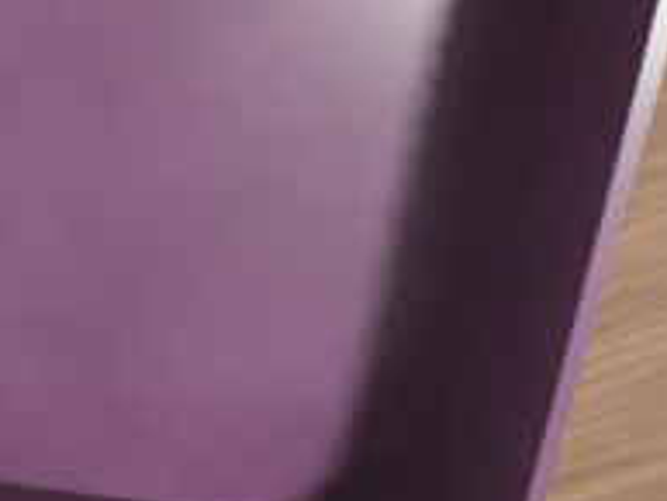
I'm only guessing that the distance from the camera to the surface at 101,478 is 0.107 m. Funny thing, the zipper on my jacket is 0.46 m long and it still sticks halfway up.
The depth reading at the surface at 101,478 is 0.43 m.
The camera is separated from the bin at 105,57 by 0.383 m.
